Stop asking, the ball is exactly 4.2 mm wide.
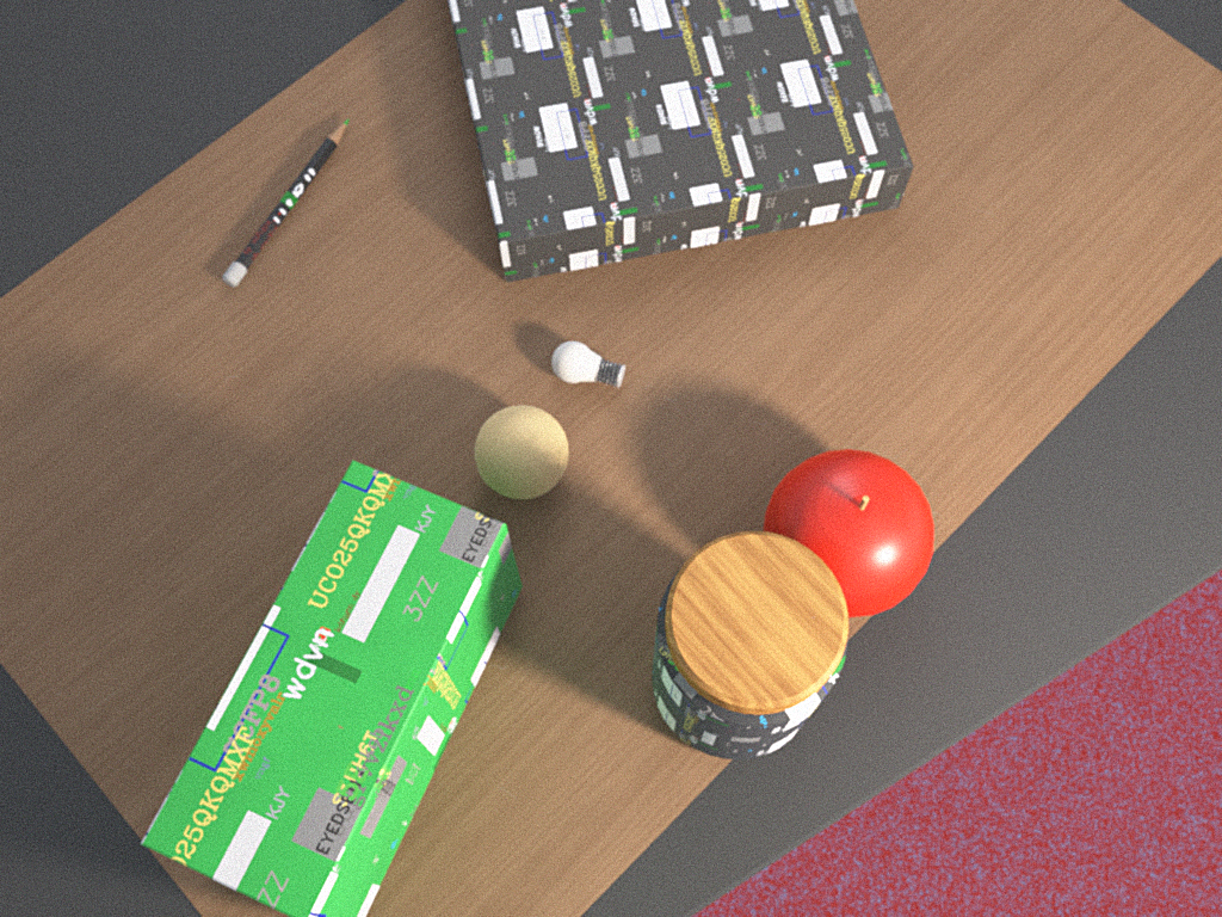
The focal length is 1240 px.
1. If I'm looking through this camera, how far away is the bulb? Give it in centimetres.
58.6 cm
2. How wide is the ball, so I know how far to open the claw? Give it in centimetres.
That 4.2 mm doesn't fit this picture. I'd estimate 4.2 cm.
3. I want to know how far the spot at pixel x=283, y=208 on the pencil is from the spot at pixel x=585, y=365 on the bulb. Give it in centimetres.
18.2 cm
